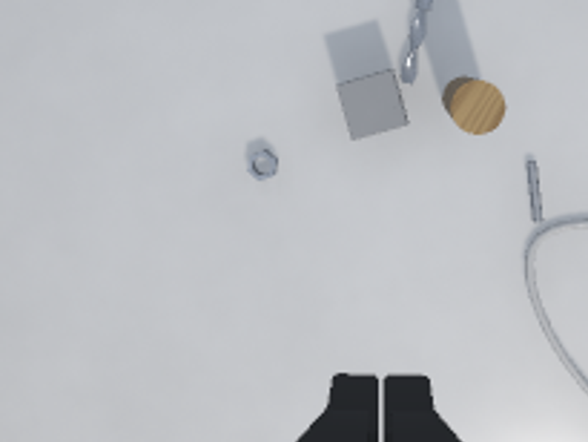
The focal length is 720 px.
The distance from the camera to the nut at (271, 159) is 43.1 cm.
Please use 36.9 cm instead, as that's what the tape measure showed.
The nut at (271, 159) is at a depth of 36.9 cm.
